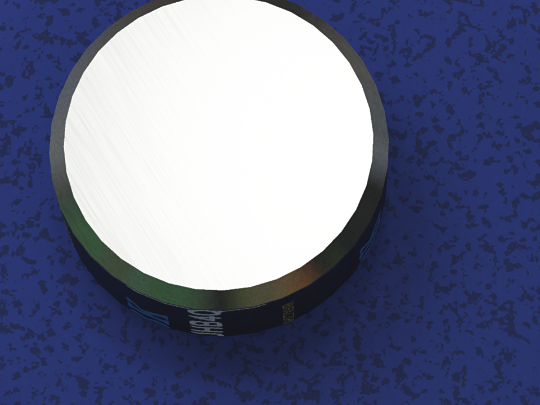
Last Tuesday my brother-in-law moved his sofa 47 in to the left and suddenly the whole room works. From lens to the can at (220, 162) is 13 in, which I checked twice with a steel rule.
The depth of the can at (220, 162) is 13 in.
